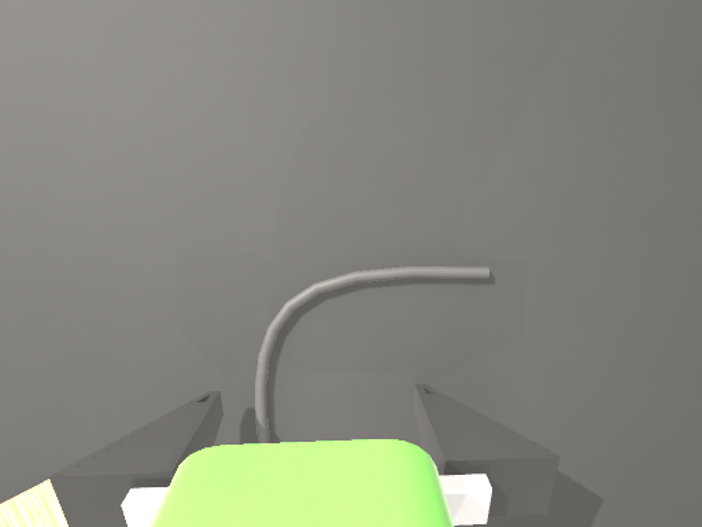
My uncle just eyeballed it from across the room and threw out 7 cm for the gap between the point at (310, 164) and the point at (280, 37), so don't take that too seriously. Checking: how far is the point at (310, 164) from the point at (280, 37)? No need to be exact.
Around 6 cm, point to point.
